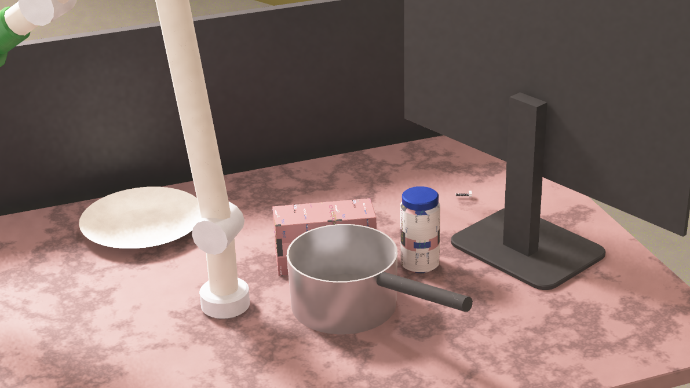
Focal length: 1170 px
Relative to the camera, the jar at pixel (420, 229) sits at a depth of 1.86m.
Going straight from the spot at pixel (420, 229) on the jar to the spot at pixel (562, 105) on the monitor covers 0.3m.
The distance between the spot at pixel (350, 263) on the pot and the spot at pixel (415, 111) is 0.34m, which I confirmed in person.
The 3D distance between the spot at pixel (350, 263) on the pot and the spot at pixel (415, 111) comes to 0.34m.
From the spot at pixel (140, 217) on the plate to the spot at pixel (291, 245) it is 0.41m.
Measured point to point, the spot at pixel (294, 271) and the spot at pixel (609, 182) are 0.52m apart.
